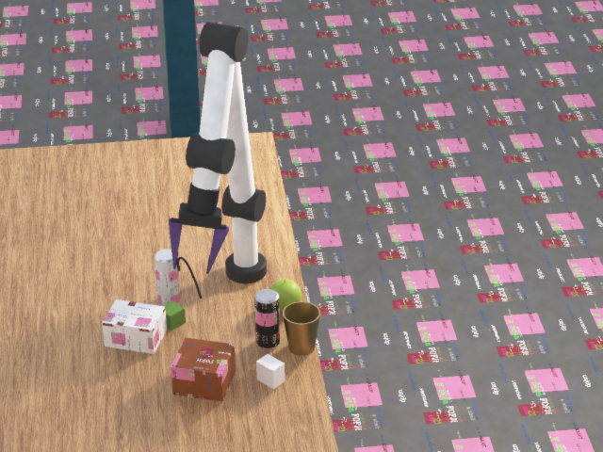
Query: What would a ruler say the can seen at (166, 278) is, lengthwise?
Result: Roughly 0.12 metres.
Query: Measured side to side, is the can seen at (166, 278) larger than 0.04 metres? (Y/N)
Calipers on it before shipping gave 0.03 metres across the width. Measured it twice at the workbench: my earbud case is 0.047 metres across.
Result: N
